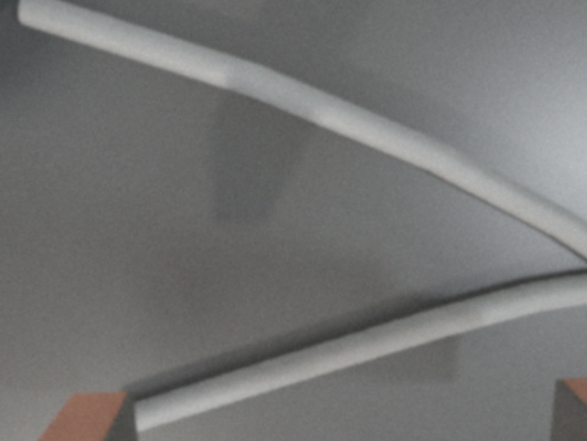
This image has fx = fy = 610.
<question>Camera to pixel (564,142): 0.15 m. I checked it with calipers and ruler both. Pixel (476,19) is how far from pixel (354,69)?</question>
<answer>Around 0.03 m</answer>
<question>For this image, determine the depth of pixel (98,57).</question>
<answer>Around 0.144 m</answer>
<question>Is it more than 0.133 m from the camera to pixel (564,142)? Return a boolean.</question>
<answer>True</answer>
